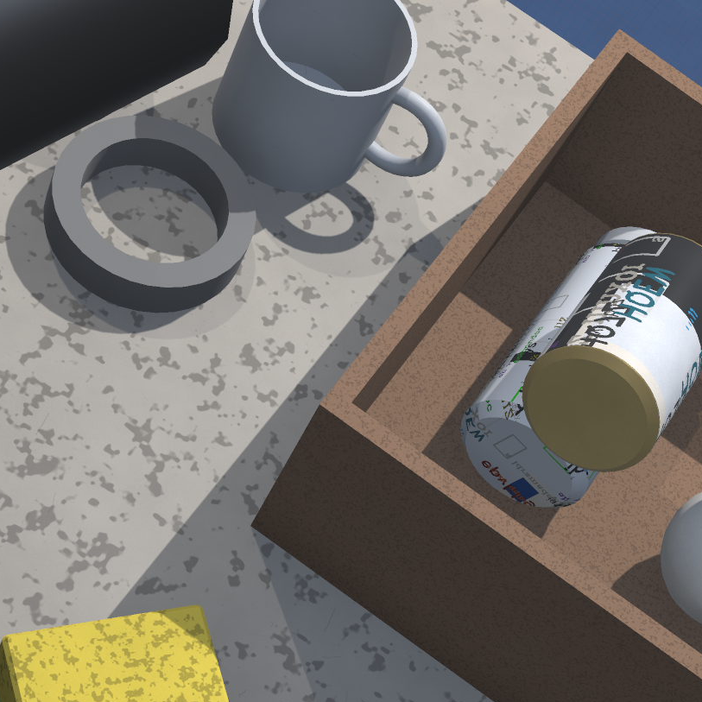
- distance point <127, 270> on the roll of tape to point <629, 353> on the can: 26.3cm
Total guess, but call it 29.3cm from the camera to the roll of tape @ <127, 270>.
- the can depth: 98.2cm
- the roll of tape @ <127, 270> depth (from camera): 108.5cm
